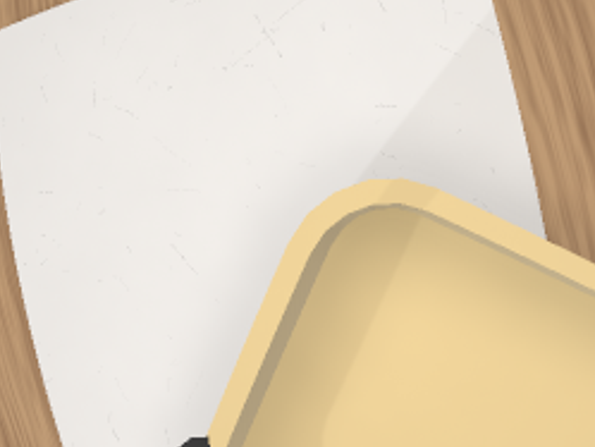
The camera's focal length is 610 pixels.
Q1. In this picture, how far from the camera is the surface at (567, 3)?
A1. ~24.3 centimeters

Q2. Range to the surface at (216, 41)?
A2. ~26.5 centimeters

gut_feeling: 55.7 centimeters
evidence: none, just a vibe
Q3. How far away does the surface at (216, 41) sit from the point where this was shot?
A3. ~26.5 centimeters

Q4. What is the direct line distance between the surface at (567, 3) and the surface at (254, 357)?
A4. ~20.2 centimeters

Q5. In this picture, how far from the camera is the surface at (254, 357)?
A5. ~19 centimeters

